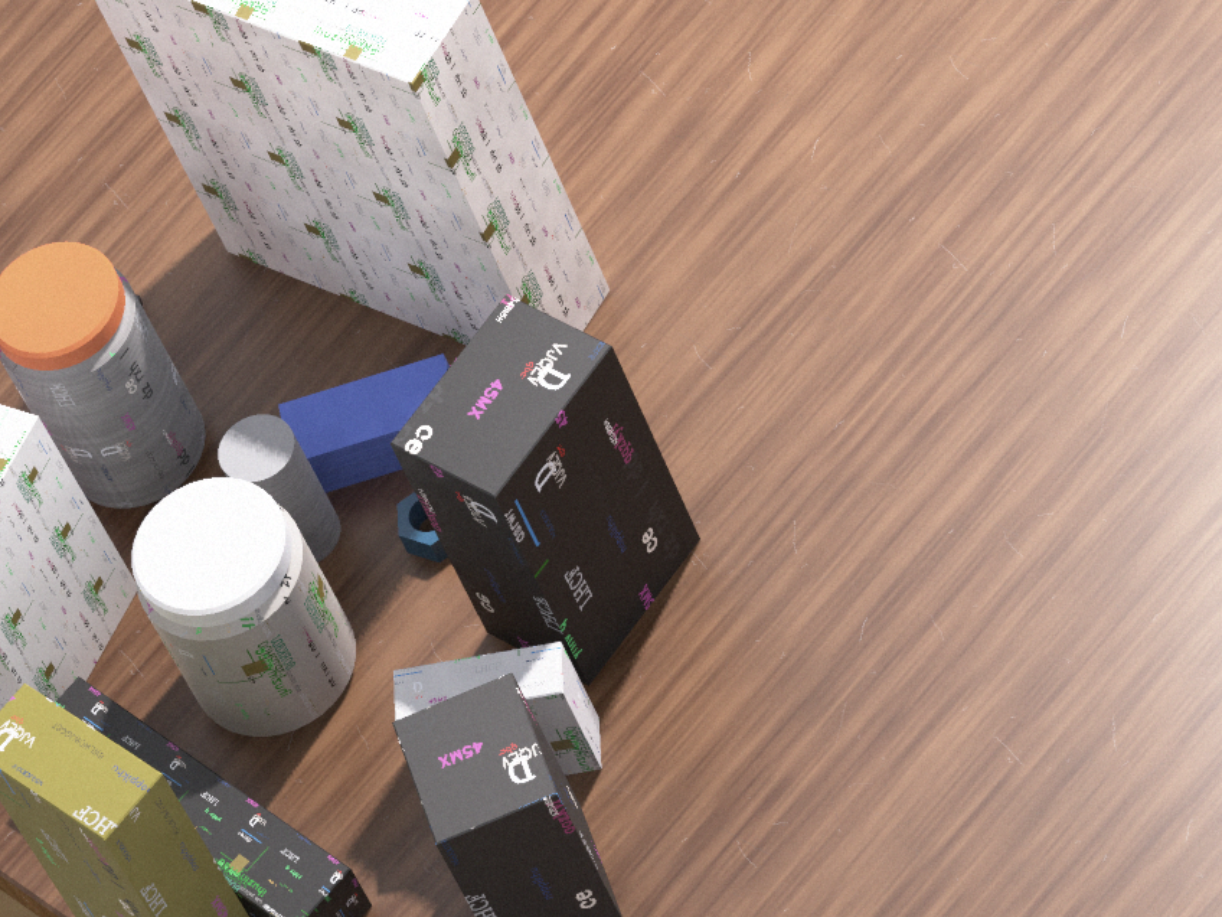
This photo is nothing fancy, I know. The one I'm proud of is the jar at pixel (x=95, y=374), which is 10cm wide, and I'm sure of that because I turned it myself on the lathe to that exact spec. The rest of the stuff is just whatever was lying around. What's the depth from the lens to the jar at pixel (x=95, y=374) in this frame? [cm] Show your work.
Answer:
Physical size ≈ 10.0 cm, as given
Opposite edges: (31, 410), (159, 339)
Apparent size = √((159 − 31)² + (410 − 339)²) = 146 px
Focal length ≈ 7270 px
Depth = focal length × physical size ÷ apparent size = 7270 × 10.0 ÷ 146 = 497.9 cm
